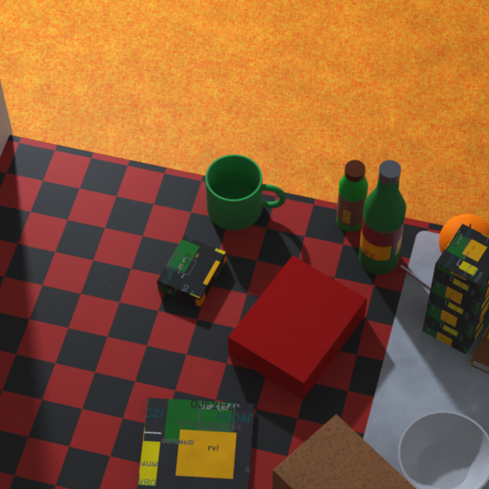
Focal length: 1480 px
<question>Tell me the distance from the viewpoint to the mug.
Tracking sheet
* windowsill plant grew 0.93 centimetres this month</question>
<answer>Roughly 228 centimetres.</answer>
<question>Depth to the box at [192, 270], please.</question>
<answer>Roughly 218 centimetres.</answer>
